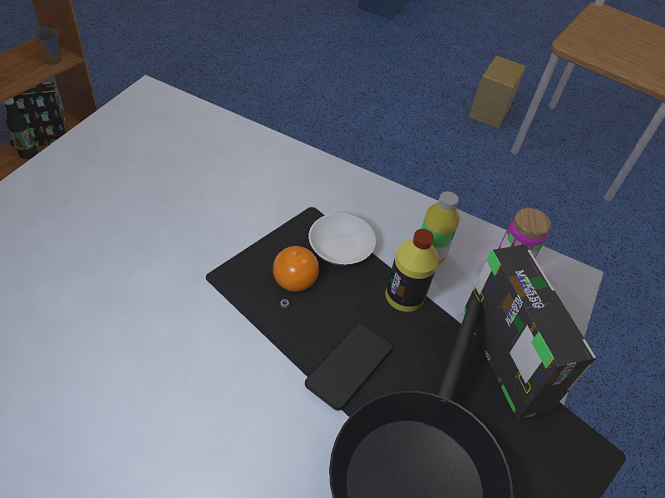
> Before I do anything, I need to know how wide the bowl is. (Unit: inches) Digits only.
4.5
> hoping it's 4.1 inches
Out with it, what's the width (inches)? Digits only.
4.5
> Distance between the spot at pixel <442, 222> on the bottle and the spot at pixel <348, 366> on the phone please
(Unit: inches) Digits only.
11.1
